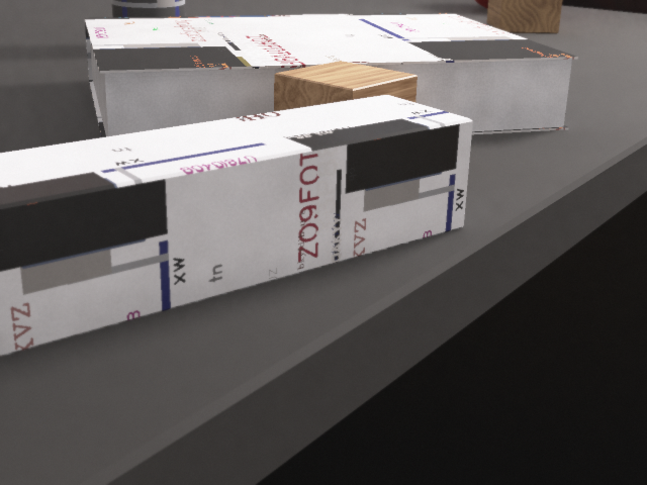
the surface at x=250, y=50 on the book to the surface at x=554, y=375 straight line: 774 mm
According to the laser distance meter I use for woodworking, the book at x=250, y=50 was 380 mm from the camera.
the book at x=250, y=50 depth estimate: 380 mm
